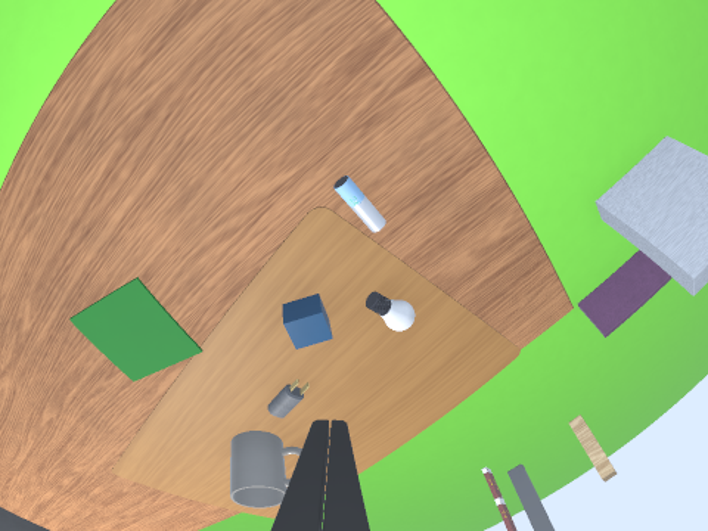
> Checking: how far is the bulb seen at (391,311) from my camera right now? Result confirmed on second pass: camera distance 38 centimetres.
38 centimetres
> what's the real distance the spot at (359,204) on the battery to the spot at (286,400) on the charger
approximately 25.2 centimetres
